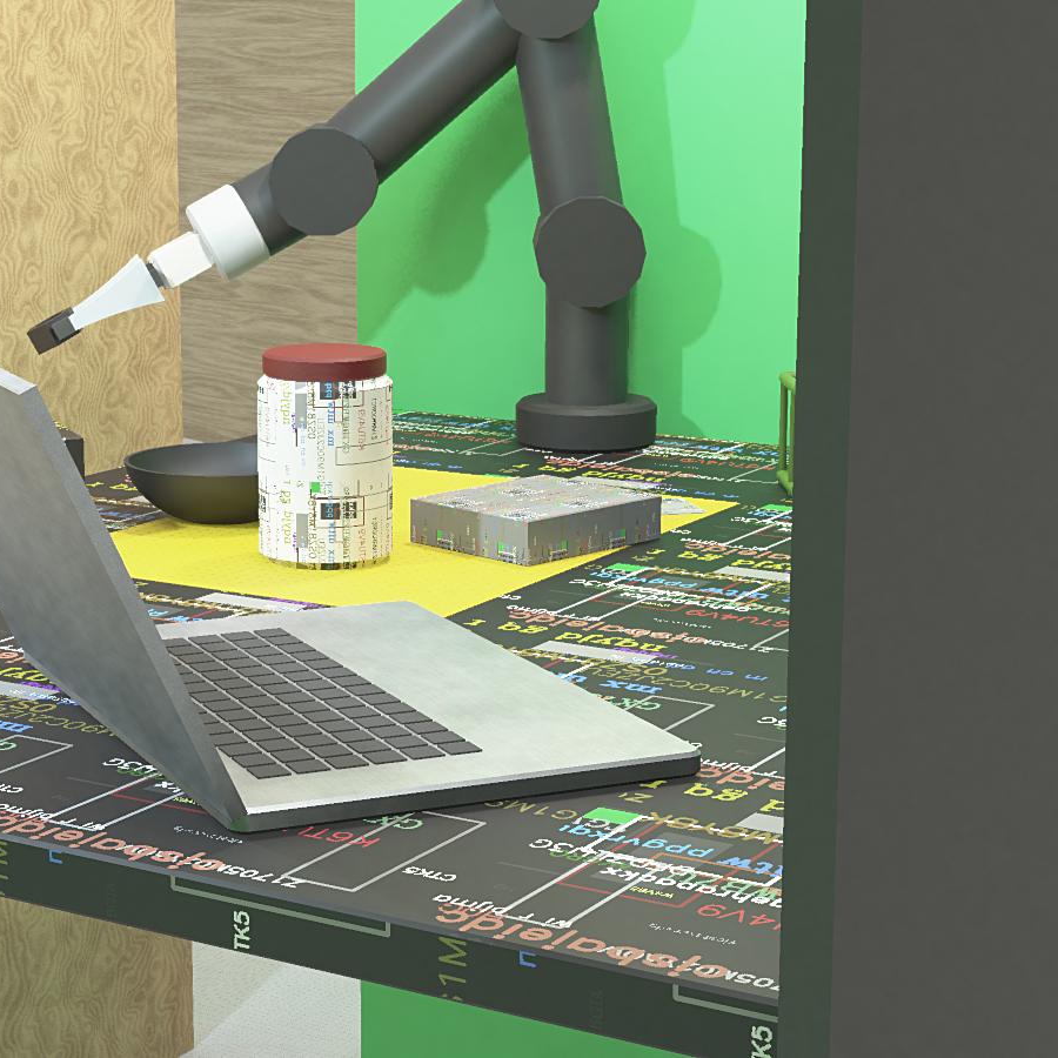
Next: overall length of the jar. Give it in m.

About 0.14 m

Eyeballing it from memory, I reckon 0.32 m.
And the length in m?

About 0.14 m

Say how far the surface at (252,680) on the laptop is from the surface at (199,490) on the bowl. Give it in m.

About 0.44 m

